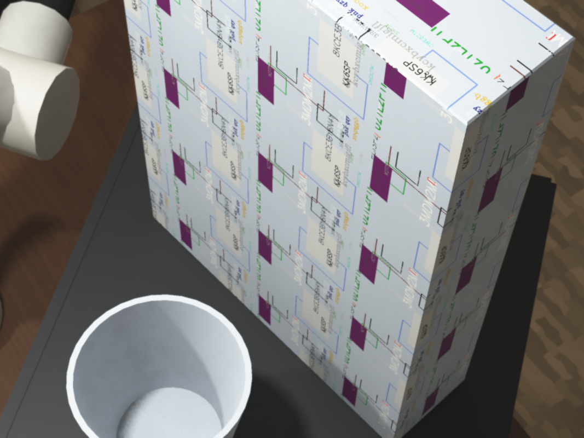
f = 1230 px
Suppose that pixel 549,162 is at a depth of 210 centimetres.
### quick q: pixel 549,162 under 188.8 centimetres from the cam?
No.

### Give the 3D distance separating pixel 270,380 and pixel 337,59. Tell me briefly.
It comes to 27 centimetres.

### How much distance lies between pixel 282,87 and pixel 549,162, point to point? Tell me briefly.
165.3 centimetres

